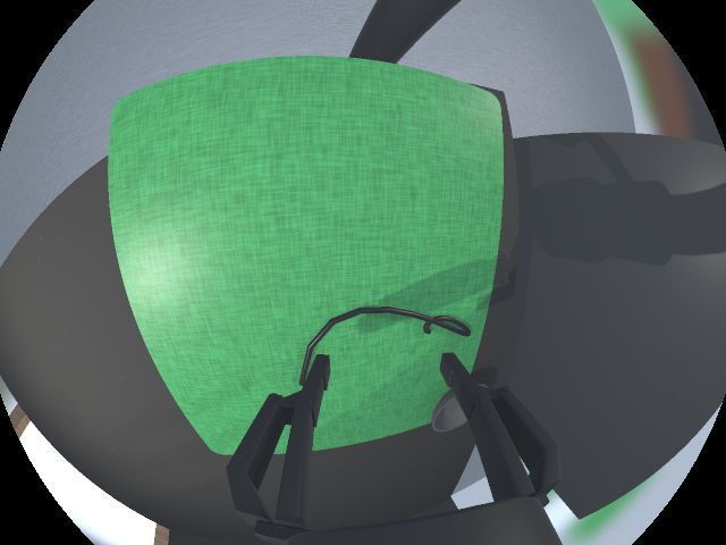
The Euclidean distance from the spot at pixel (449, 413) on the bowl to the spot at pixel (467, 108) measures 33.7 centimetres.
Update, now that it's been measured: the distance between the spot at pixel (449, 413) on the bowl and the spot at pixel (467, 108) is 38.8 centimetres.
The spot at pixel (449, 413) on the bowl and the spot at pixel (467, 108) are 38.8 centimetres apart.
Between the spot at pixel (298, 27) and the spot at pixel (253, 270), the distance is 109.2 centimetres.
